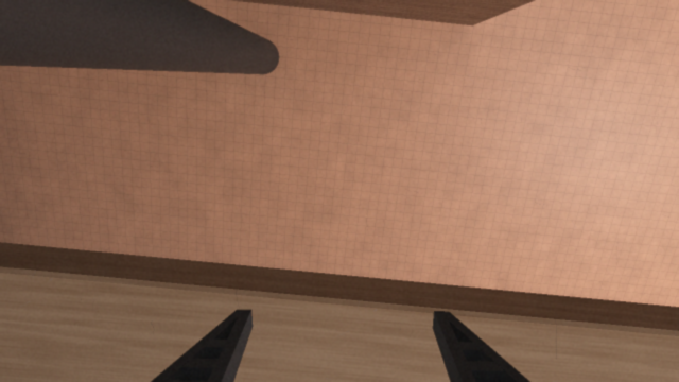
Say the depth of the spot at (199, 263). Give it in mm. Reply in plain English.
Roughly 222 millimetres from the viewpoint.
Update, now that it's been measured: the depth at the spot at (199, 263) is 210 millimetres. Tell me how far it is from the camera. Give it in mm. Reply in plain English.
It's 210 millimetres away.
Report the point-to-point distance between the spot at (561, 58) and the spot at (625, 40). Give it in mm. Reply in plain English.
It comes to 151 millimetres.
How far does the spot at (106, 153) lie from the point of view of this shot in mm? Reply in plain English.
The depth is 1046 millimetres.
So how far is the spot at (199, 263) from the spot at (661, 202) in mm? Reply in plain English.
Straight line: 1266 millimetres.
